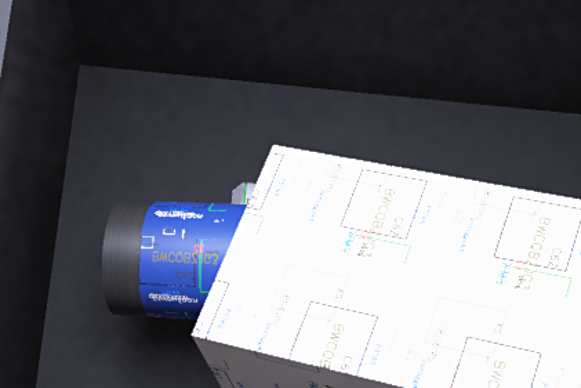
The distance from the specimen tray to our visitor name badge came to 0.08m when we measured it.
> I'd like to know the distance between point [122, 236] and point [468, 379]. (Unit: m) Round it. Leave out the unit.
0.2
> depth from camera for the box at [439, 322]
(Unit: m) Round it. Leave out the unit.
0.46
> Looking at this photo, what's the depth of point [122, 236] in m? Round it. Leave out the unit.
0.6
